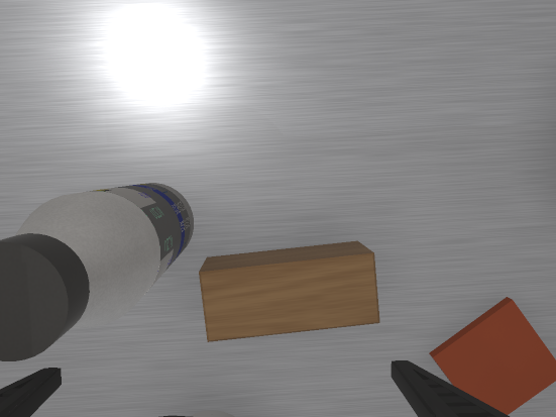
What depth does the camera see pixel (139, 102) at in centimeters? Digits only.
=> 23.5
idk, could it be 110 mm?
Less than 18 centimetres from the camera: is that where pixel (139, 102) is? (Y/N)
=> N
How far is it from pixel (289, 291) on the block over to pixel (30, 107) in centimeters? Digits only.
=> 18
